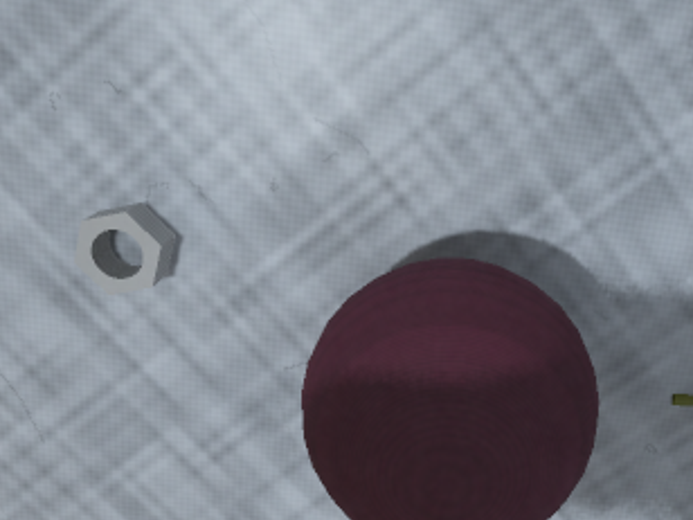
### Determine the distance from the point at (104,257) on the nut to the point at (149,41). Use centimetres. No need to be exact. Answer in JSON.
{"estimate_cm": 5}

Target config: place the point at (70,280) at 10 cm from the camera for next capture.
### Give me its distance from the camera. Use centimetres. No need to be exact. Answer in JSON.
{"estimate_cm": 22}

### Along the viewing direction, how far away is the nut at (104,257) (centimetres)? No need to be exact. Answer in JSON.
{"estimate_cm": 21}

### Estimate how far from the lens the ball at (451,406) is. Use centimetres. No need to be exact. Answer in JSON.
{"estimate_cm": 14}

